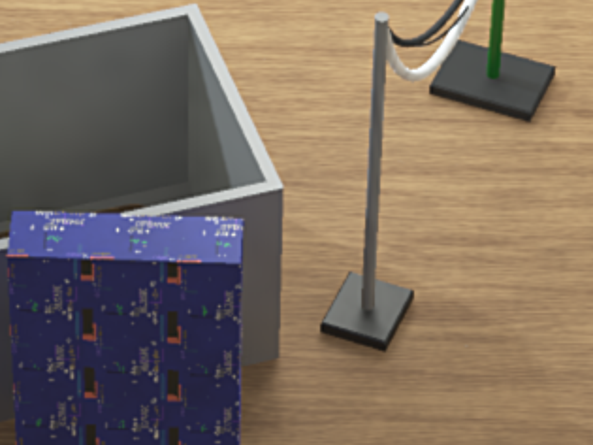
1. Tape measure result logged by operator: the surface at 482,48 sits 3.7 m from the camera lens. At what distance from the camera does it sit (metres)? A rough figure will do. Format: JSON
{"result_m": 3.7}
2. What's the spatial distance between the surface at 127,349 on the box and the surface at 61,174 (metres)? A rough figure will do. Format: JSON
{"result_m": 0.4}
